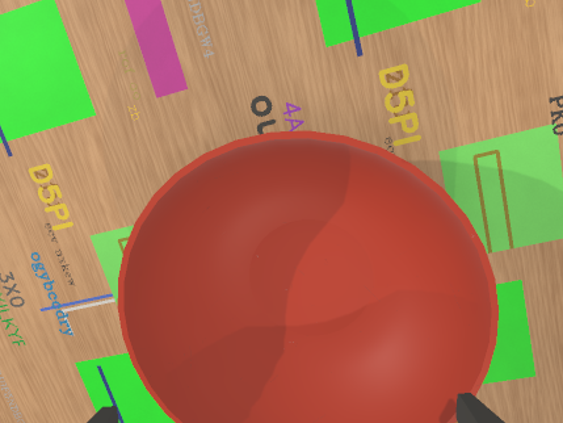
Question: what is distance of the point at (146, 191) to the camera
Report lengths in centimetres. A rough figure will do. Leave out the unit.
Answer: 28

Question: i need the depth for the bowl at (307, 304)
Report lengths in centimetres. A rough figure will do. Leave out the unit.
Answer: 28

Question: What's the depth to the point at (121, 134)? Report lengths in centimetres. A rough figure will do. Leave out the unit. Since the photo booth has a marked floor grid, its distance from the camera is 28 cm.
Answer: 28

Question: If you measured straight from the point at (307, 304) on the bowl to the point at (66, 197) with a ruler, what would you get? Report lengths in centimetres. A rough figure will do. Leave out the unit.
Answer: 15

